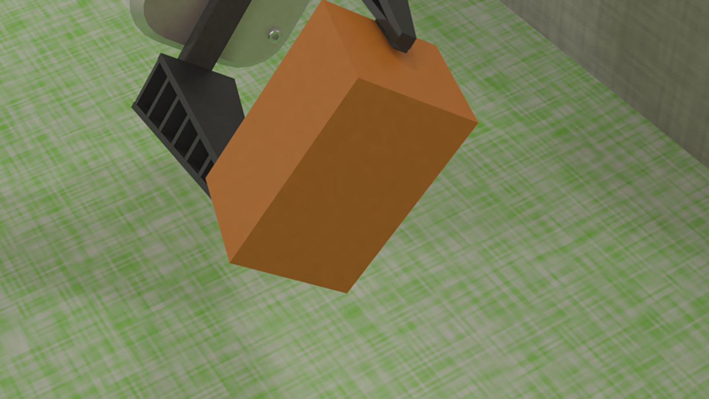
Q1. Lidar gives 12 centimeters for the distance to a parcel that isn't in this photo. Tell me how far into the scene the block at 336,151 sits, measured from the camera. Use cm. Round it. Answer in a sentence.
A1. The distance from the camera to the block at 336,151 is 31 centimeters.

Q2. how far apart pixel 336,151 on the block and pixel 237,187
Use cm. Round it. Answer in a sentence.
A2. A string stretched from pixel 336,151 on the block to pixel 237,187 would measure 4 centimeters.

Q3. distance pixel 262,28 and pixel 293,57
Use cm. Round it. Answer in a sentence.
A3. Measured point to point, pixel 262,28 and pixel 293,57 are 11 centimeters apart.

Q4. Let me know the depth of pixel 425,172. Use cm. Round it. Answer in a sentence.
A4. The z-distance from the camera to pixel 425,172 is 32 centimeters.

